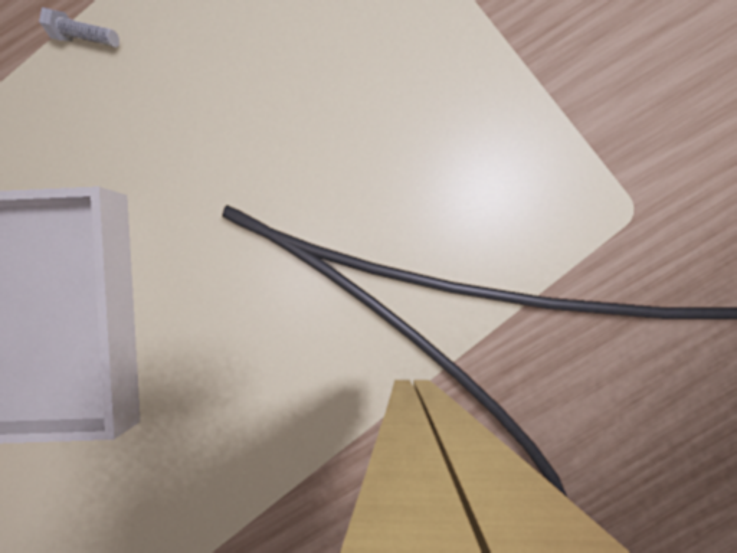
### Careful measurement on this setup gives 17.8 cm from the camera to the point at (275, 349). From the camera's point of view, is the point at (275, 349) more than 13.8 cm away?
Yes

